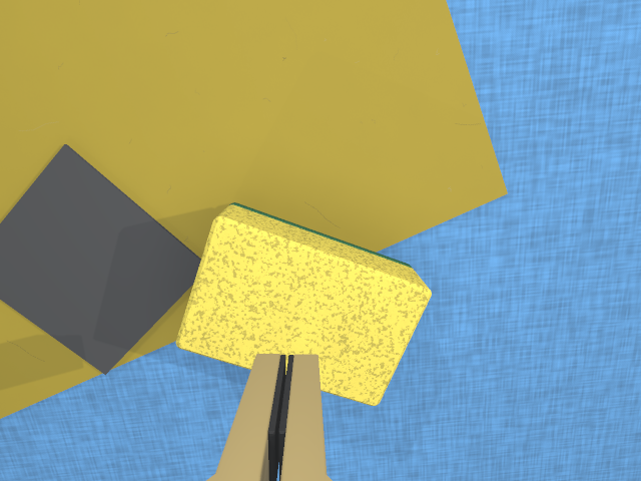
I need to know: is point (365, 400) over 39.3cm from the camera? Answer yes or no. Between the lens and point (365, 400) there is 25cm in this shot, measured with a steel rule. no
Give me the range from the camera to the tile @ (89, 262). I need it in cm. 26.7
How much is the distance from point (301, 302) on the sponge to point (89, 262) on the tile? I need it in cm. 15.7
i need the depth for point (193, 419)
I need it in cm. 31
